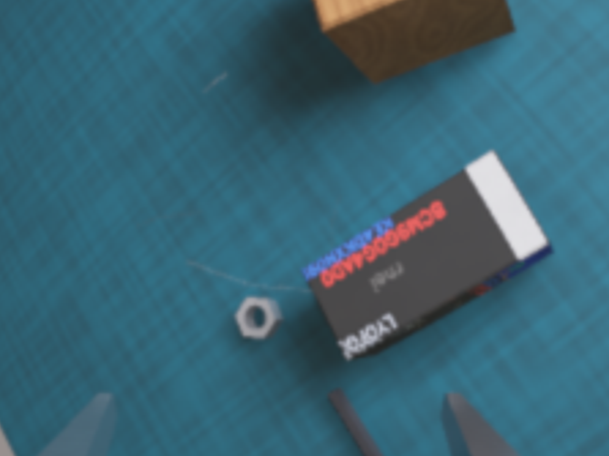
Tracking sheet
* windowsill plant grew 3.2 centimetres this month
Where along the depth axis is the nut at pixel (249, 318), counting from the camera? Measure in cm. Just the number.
23.9
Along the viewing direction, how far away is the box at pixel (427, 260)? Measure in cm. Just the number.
19.1
